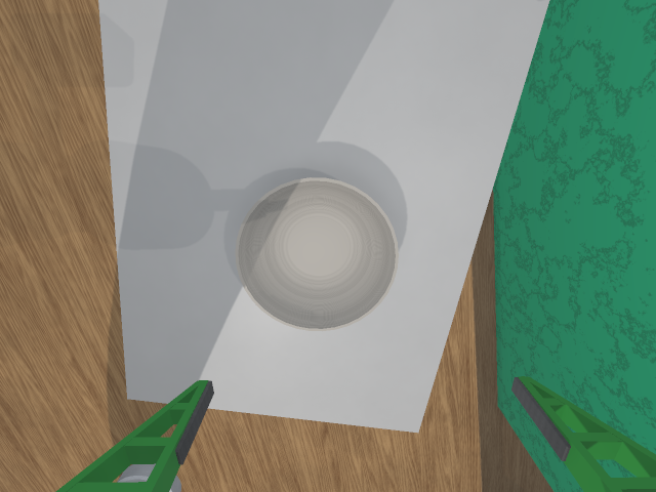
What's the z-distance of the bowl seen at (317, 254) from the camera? 338 millimeters
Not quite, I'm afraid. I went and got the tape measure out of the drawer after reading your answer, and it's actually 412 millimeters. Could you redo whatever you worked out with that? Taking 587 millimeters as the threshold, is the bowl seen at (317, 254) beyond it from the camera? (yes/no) No
